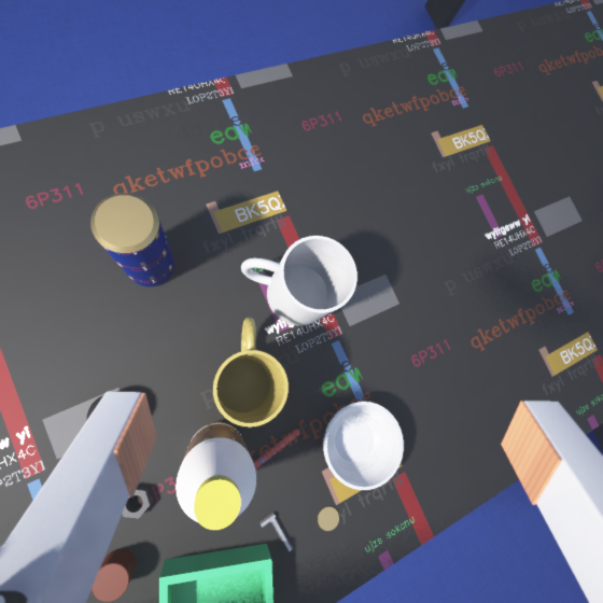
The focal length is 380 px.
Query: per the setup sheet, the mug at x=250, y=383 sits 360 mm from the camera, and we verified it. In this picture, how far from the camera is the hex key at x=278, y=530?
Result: 340 mm
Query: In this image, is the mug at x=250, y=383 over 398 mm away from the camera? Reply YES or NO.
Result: NO
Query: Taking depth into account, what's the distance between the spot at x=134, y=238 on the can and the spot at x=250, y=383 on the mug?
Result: 170 mm
